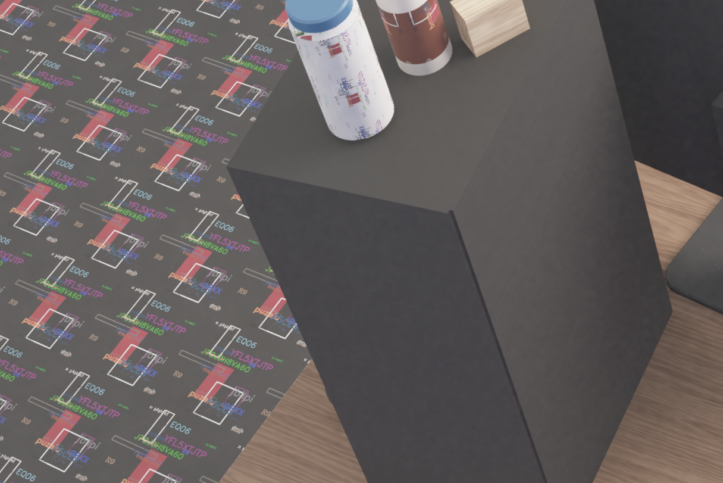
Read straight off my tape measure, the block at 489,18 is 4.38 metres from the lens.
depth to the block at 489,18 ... 4.38 metres
